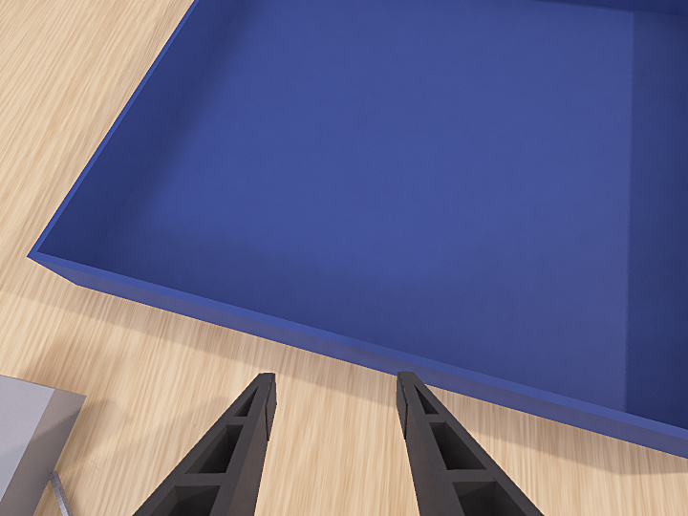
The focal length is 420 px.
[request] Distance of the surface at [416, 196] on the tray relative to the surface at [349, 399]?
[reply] 0.111 meters
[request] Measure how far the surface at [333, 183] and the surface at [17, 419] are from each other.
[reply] 0.179 meters
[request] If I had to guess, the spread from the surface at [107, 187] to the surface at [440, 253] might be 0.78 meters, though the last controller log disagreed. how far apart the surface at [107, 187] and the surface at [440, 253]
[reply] 0.178 meters
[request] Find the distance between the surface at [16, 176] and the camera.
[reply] 0.256 meters
